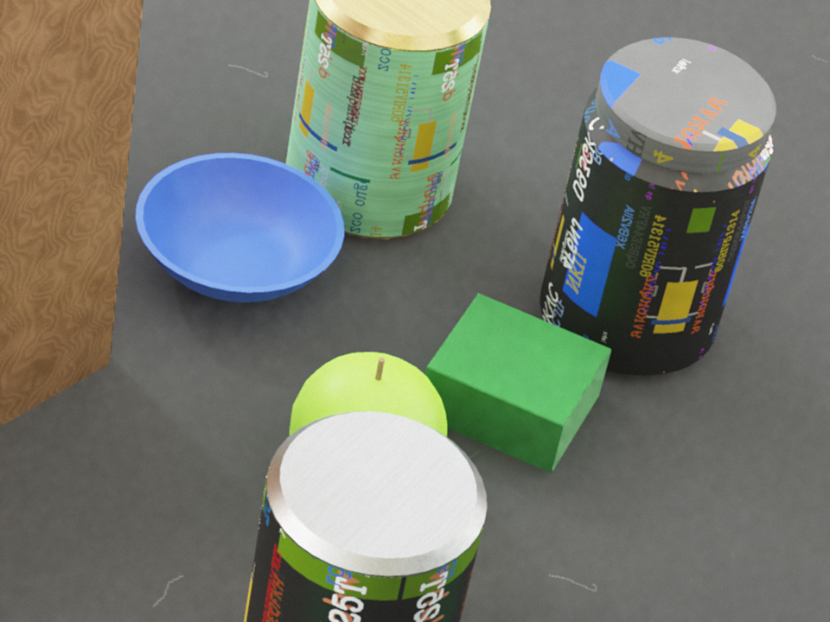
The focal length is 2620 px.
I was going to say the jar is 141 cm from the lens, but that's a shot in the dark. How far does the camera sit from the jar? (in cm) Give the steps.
Physical size ≈ 7.5 cm
Opposite edges: (568, 179), (746, 234)
Size in pixels = √((746 - 568)² + (234 - 179)²) = 186 px
Distance from the camera = focal length × physical size / size in pixels = 2620 × 7.5 / 186 = 105.6 cm
